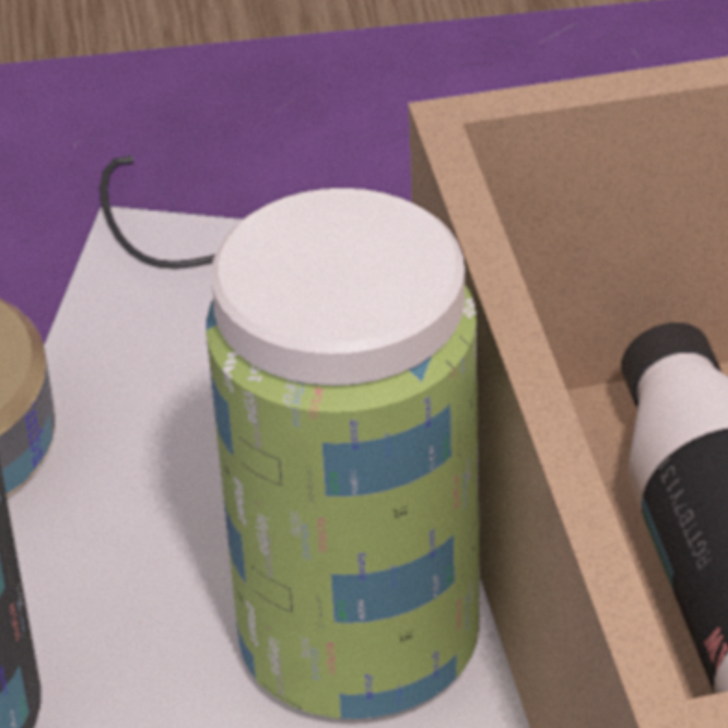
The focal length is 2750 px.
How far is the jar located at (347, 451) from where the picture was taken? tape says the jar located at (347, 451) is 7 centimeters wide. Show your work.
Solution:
Physical size = 7.0 cm (from the question)
Opposite edges: (219, 456), (477, 451)
Size in the image = √((477 - 219)² + (456 - 451)²) = 258 px
Depth = focal length · physical size / size in the image = 2750 · 7.0 / 258 = 74.6 cm
